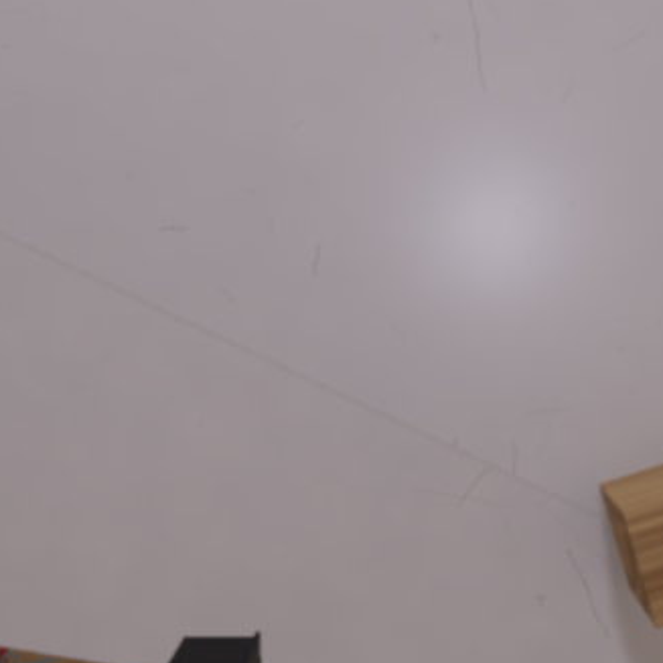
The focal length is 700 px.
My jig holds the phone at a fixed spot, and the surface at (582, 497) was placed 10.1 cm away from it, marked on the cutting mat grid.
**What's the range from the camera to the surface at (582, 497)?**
10.1 cm

